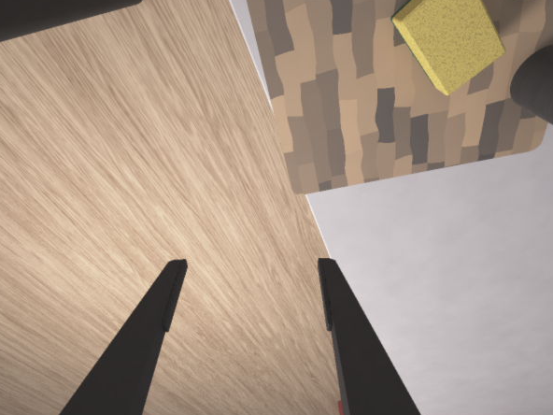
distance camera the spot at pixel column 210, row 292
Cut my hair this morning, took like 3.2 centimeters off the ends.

About 194.7 centimeters

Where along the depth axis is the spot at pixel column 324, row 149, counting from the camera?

About 39.9 centimeters

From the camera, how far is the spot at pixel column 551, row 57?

About 31 centimeters

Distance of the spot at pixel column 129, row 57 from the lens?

About 113.8 centimeters

